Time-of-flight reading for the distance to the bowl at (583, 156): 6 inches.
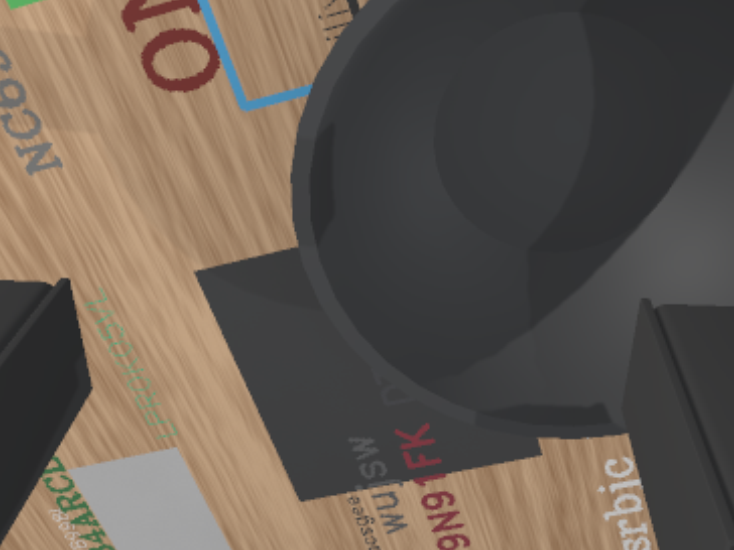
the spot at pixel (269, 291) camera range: 7 inches
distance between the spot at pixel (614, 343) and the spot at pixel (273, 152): 3 inches
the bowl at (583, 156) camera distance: 6 inches
